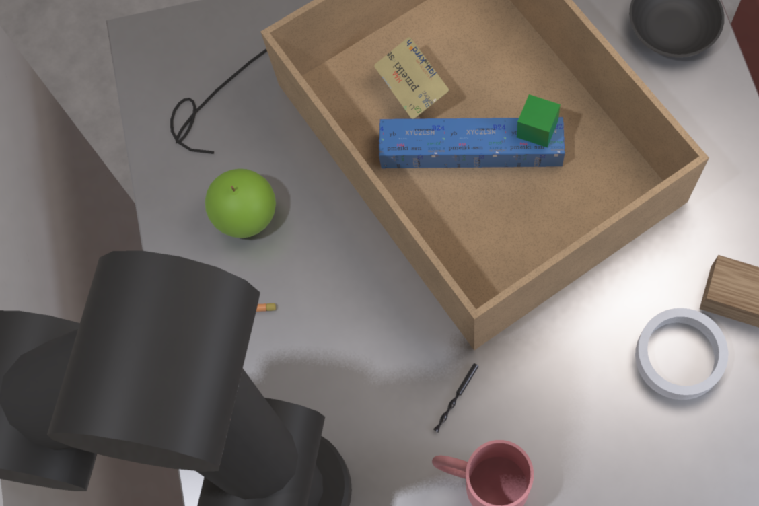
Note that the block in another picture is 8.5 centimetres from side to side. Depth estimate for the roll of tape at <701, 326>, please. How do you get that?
Physical size ≈ 9.5 cm
Opposite edges: (643, 328), (719, 379)
Apparent size = sqrt((719 - 643)^2 + (379 - 328)^2) = 92 px
Focal length ≈ 1080 px
Depth = focal length * physical size / apparent size = 1080 * 9.5 / 92 = 111.5 cm
